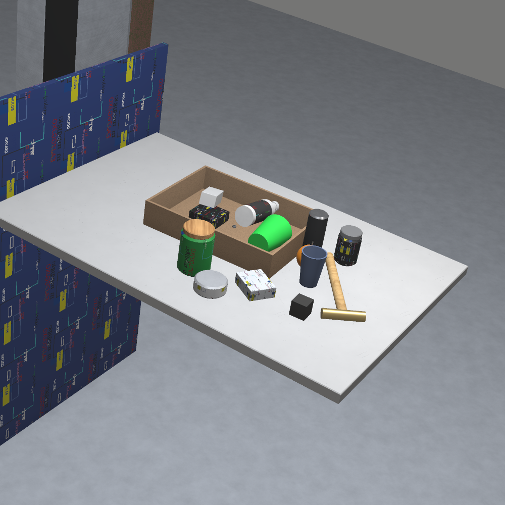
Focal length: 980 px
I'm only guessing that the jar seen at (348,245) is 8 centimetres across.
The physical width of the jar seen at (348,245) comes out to 6 centimetres.
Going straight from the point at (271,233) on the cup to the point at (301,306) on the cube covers 28 centimetres.
